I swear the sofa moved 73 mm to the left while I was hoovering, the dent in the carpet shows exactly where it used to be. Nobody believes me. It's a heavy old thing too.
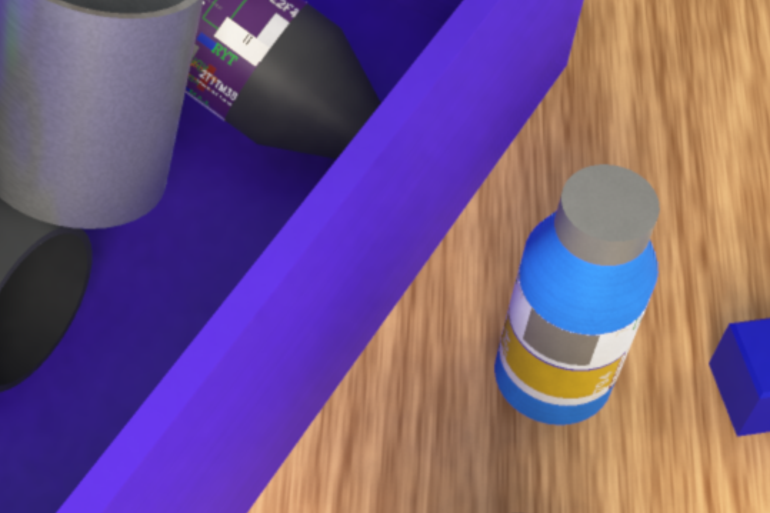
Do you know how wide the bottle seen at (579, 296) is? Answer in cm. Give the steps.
Depth ≈ 44.8 cm
Endpoints: (519, 270), (640, 318)
Apparent size = √((640 − 519)² + (318 − 270)²) = 130 px
Focal length ≈ 1380 px
Physical size = depth × apparent size / focal length = 44.8 × 130 / 1380 = 4.2 cm
